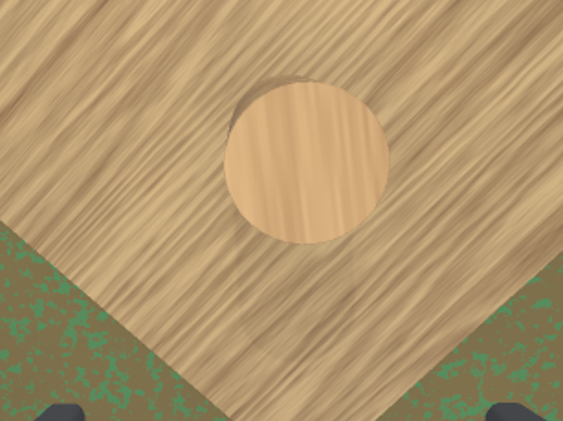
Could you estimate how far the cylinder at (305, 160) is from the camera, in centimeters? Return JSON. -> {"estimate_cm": 16}
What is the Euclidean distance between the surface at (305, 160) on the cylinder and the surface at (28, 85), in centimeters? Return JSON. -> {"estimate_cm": 12.1}
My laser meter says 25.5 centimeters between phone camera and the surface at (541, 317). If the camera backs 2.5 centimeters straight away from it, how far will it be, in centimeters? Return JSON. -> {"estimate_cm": 28}
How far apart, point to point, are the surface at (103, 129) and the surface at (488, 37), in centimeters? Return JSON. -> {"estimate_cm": 14.6}
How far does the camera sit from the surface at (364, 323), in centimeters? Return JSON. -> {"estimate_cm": 24.9}
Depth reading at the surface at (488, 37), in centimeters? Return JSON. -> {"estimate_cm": 22.4}
